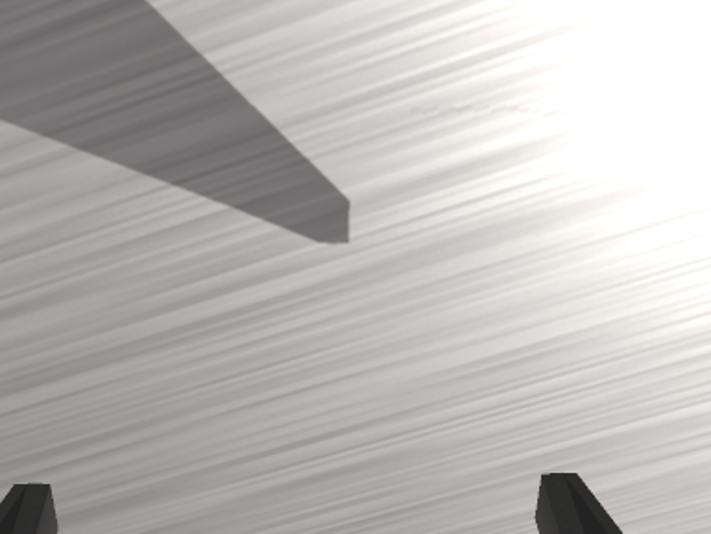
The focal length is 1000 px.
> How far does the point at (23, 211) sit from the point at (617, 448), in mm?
104
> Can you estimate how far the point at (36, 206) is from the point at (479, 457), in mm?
84
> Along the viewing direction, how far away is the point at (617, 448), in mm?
171
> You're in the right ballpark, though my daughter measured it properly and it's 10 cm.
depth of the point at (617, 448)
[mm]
100
